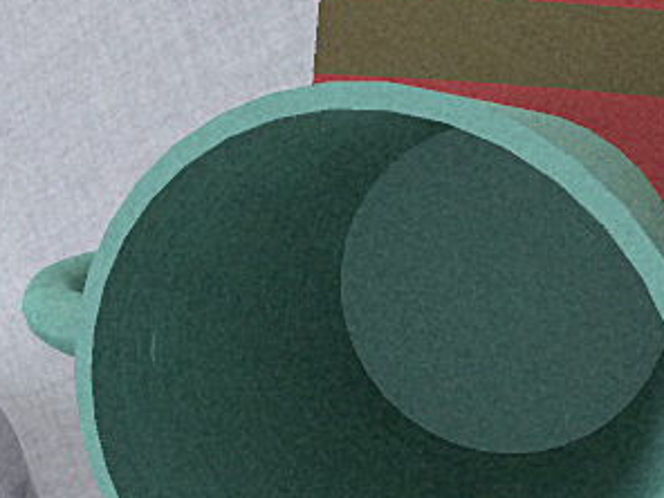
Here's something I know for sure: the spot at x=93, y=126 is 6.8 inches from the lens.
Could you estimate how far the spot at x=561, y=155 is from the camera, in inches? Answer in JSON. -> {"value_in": 2.5}
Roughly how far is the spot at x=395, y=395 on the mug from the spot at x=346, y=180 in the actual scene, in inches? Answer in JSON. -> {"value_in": 1.7}
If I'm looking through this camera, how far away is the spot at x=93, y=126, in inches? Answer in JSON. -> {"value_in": 6.8}
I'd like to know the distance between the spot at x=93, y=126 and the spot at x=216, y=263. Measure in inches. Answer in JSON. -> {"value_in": 3.3}
